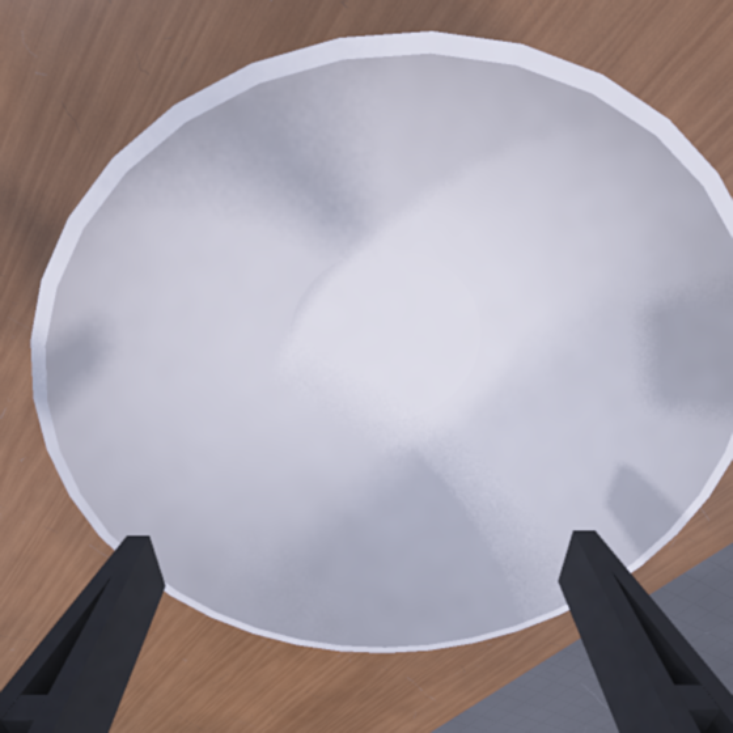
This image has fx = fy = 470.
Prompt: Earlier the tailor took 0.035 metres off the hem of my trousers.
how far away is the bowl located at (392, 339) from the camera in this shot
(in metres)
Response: 0.174

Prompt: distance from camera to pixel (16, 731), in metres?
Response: 0.064

